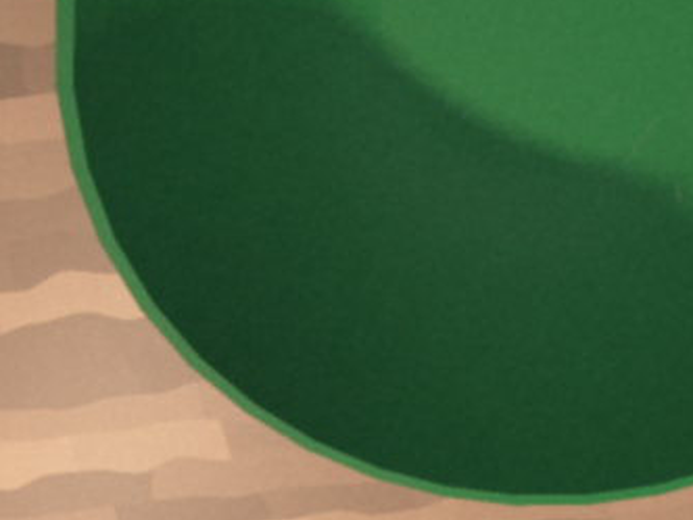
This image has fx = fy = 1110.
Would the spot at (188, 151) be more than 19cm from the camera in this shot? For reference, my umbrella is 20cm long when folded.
yes

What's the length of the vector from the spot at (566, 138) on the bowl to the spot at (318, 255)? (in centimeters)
I get 6.3cm.

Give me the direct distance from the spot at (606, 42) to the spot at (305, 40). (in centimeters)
Approximately 6.5cm.

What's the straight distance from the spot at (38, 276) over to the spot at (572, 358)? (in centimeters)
13.4cm

